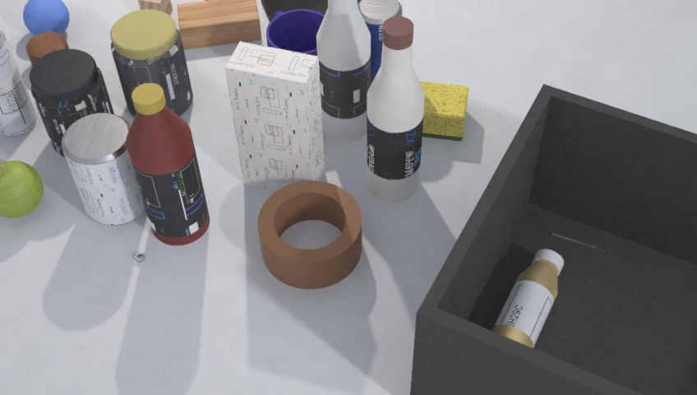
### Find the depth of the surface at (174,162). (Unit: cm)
89.7 cm

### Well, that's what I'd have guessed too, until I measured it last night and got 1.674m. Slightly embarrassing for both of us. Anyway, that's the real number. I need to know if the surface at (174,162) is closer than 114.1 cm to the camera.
No

